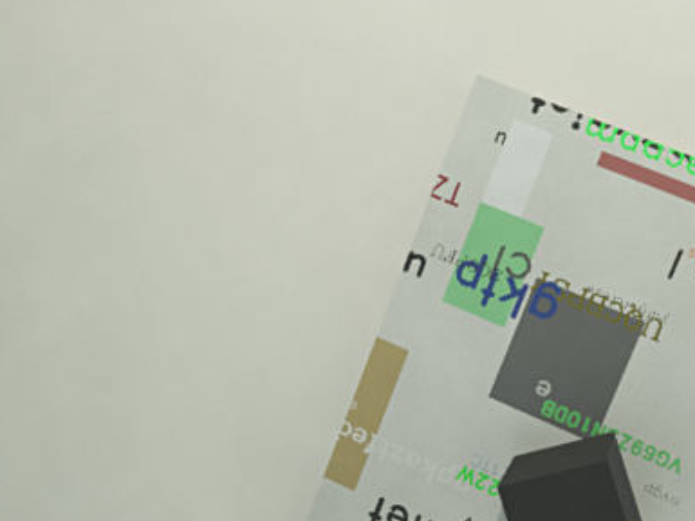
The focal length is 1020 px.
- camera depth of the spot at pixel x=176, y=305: 38.2 centimetres.
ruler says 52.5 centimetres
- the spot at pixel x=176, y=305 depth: 52.5 centimetres.
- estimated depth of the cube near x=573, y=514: 40.1 centimetres.
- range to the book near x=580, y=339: 44 centimetres.
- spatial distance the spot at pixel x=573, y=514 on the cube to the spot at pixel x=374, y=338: 13.6 centimetres.
